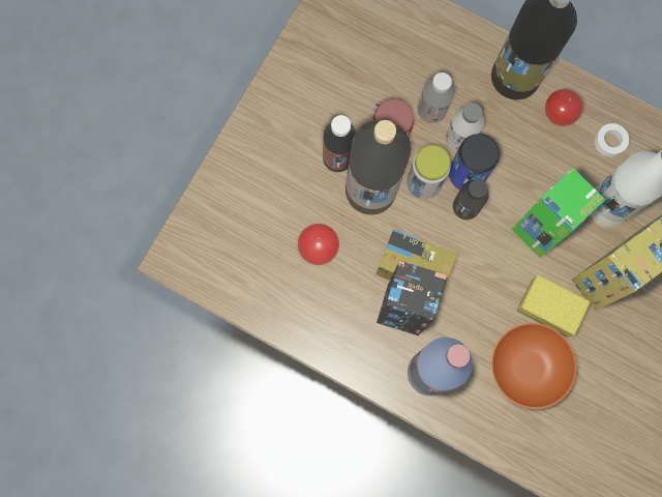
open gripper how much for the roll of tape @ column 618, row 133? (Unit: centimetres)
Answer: 6 centimeters.
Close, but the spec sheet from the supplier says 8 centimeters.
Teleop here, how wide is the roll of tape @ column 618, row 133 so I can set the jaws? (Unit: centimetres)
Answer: 8 centimeters.
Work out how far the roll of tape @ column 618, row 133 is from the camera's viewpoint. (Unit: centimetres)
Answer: 223 centimeters.
